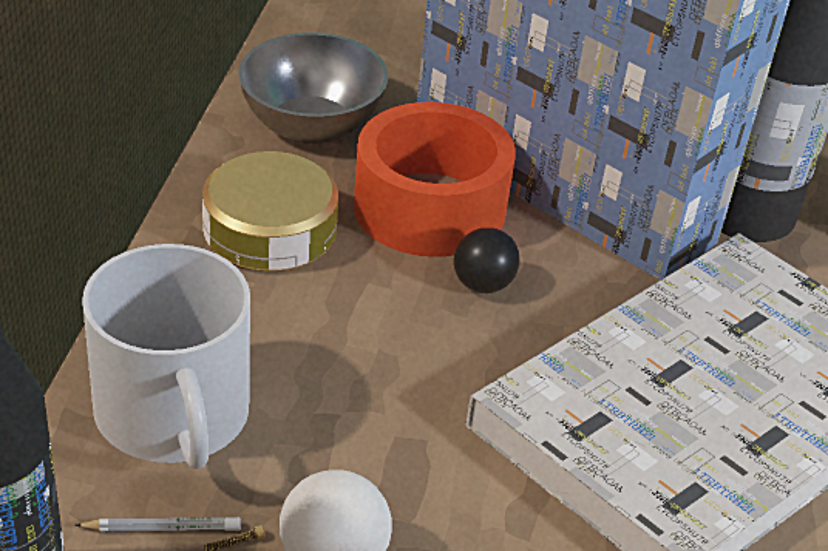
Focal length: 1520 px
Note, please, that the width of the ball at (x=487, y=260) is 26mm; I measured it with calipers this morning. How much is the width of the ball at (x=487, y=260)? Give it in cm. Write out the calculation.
Physical size ≈ 2.6 cm (as stated)
Answer: 2.6 cm
